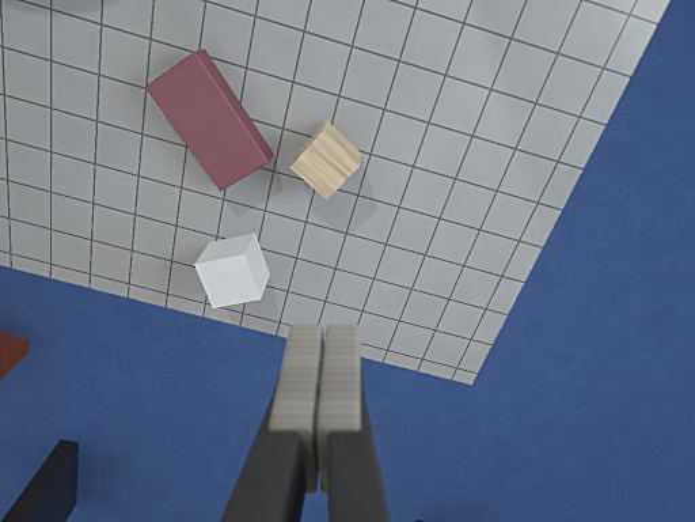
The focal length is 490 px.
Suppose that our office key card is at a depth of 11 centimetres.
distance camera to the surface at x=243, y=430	175.5 centimetres.
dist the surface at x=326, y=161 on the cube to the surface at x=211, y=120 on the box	7.9 centimetres.
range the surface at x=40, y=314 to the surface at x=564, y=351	165.9 centimetres.
